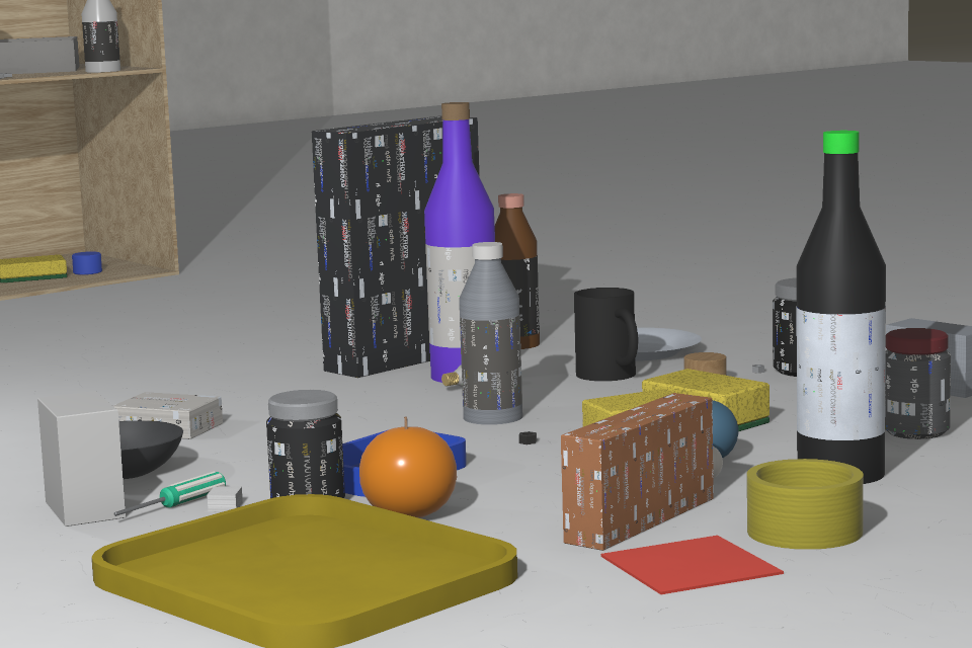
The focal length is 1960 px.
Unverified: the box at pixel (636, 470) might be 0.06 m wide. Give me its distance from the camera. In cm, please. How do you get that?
Real size ≈ 9.7 cm
Edge pixels: (617, 414), (658, 524)
Size in pixels = sqrt((658 - 617)^2 + (524 - 414)^2) = 117 px
Depth = focal length * real size / size in pixels = 1960 * 9.7 / 117 = 162.5 cm
